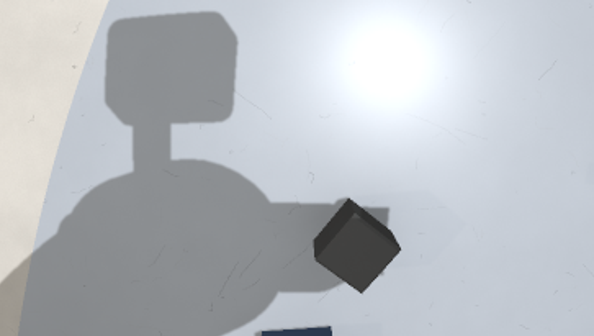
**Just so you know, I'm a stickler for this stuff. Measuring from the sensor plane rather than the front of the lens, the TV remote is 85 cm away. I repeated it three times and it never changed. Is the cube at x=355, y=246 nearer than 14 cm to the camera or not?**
Nope.

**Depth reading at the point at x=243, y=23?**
19.1 cm.

